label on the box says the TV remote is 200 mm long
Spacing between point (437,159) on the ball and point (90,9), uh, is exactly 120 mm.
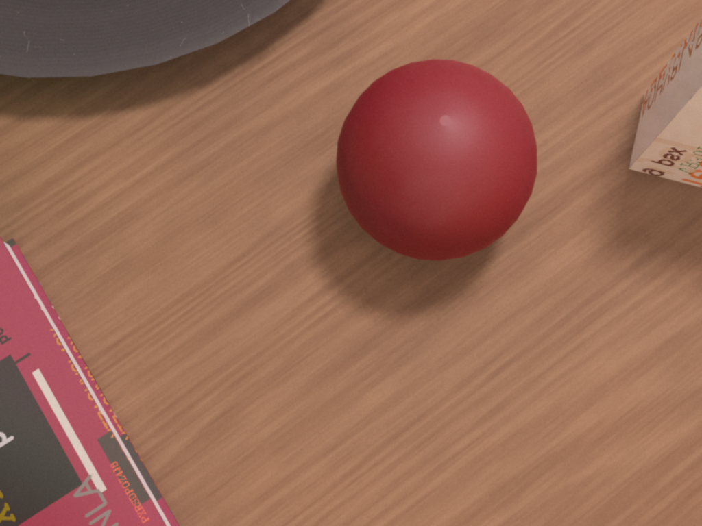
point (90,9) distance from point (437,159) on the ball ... 120 mm.
